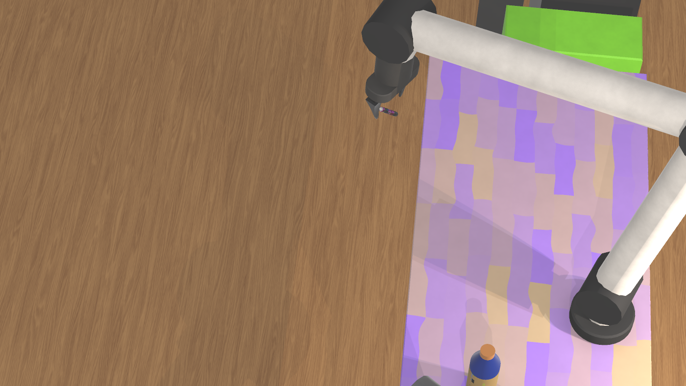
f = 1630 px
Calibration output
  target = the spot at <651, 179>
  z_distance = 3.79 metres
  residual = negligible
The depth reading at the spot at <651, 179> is 3.79 metres.
